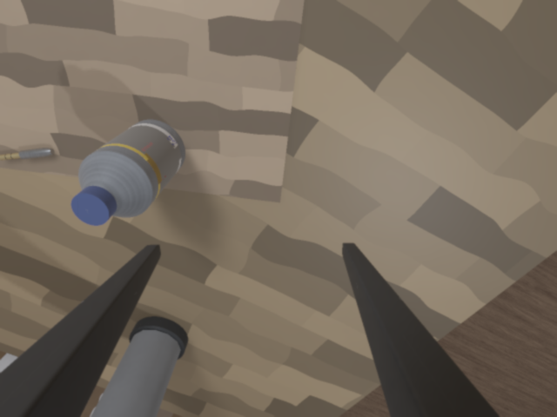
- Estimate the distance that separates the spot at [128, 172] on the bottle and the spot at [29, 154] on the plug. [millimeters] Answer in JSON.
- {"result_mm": 193}
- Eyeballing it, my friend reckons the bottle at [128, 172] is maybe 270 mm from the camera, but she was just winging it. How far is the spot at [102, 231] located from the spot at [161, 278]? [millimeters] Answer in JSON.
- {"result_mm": 103}
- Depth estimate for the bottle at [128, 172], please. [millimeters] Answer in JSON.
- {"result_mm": 285}
